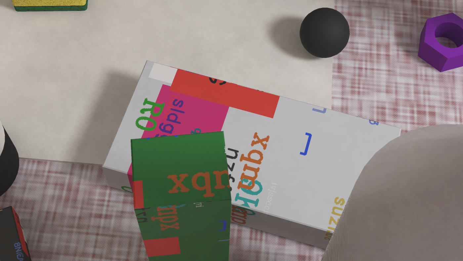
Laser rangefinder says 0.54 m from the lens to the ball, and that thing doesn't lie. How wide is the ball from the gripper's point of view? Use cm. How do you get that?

Distance = 54.0 cm (given)
Edges: (299, 32), (349, 32)
Size in pixels = 349 − 299 = 50 px
Focal length ≈ 710 px
True size = distance × size in pixels / focal length = 54.0 × 50 / 710 = 3.8 cm
